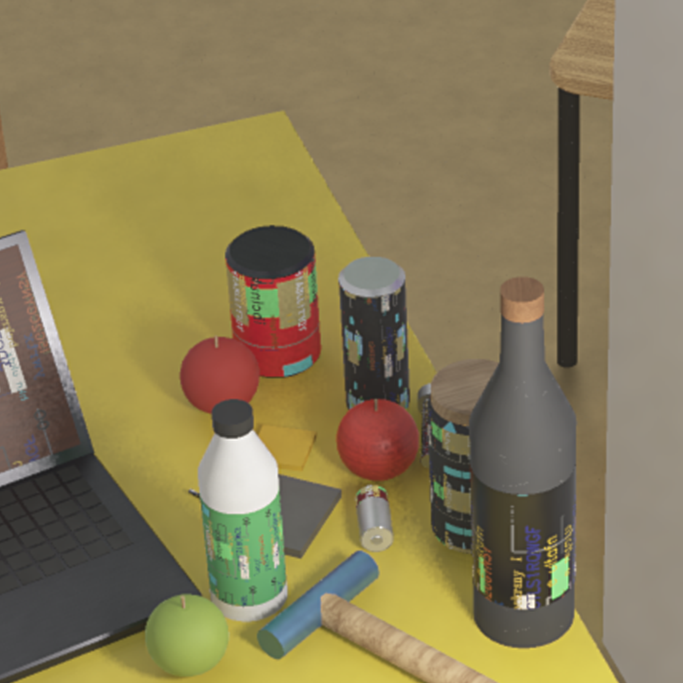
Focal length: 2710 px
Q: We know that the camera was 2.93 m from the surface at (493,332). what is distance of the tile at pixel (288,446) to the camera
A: Approx. 1.74 m.
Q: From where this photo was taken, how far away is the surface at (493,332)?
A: 2.93 m.
